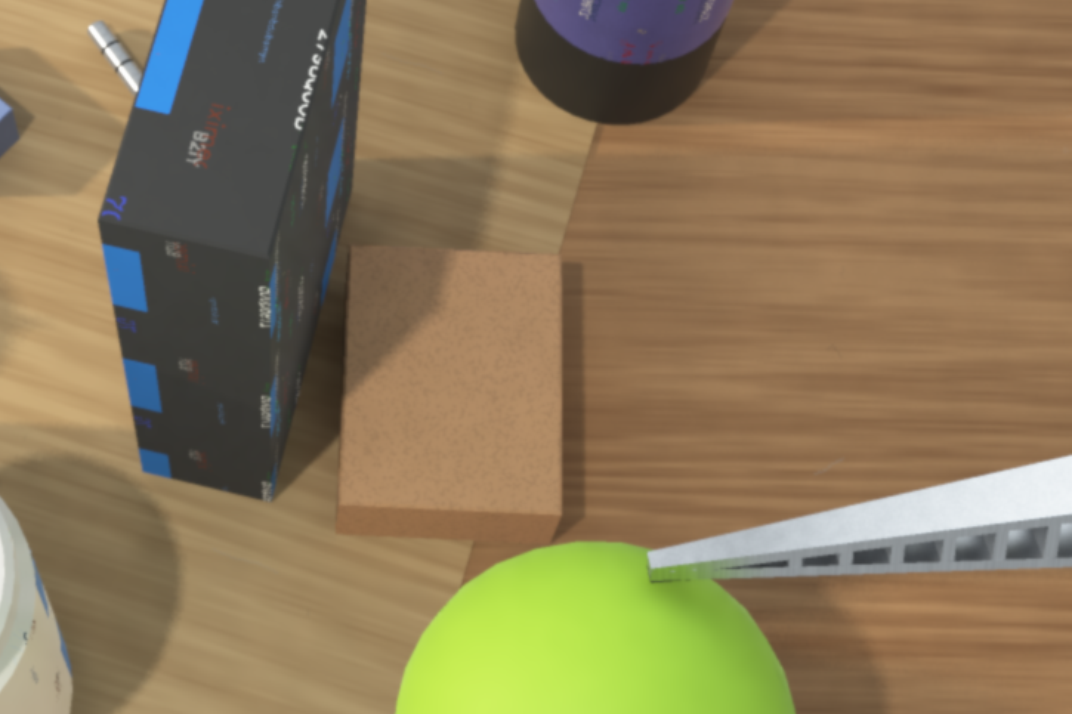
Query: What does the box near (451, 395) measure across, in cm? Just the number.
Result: 5.9
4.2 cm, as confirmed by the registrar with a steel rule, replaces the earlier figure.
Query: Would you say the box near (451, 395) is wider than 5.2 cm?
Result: No.
